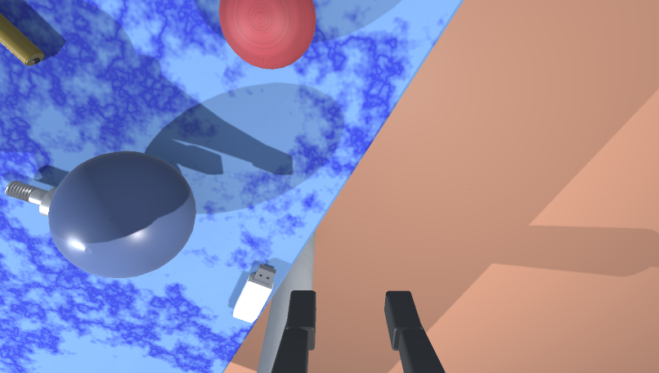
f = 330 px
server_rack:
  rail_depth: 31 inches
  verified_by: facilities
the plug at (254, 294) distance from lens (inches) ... 9.2
